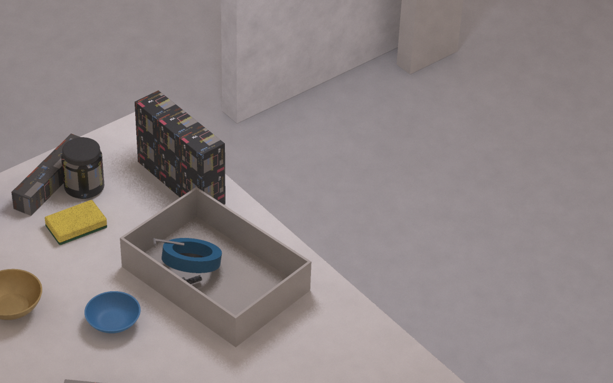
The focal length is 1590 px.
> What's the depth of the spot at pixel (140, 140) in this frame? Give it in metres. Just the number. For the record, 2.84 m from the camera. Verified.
2.84
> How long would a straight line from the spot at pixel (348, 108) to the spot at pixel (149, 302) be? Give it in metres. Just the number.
1.37
